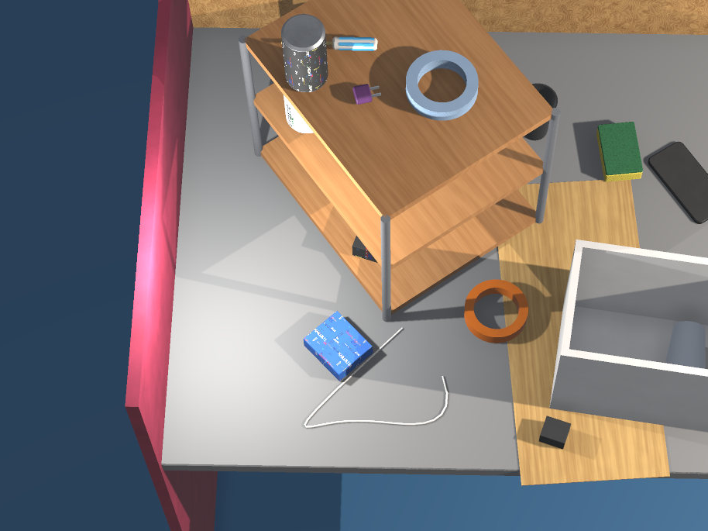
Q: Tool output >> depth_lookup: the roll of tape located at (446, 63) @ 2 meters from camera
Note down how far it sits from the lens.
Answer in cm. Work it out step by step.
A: Depth ≈ 200.0 cm (as stated)
No estimate is needed, so the answer is 200.0 cm.
